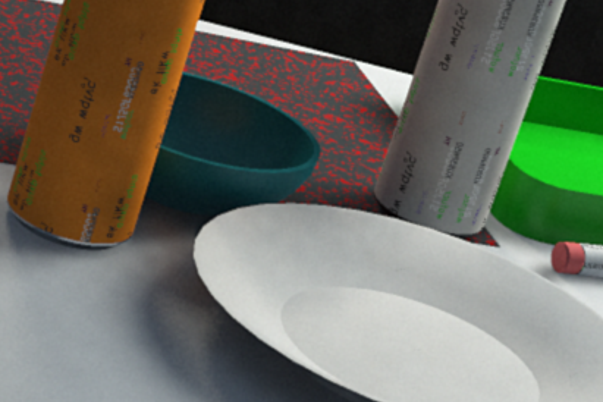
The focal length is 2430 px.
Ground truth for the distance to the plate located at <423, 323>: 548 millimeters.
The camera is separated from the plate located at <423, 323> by 548 millimeters.
